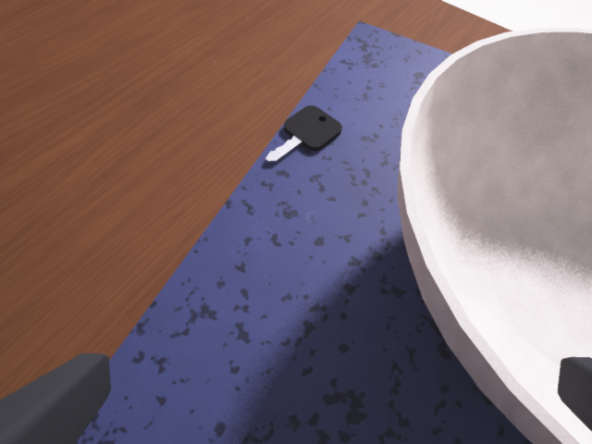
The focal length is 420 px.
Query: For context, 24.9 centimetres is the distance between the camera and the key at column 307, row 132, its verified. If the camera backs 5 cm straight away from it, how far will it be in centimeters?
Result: It works out to 29.9 cm.
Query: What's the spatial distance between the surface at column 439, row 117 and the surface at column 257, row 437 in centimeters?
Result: Straight line: 16 cm.
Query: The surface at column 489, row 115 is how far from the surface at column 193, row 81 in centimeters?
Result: I get 17.9 cm.
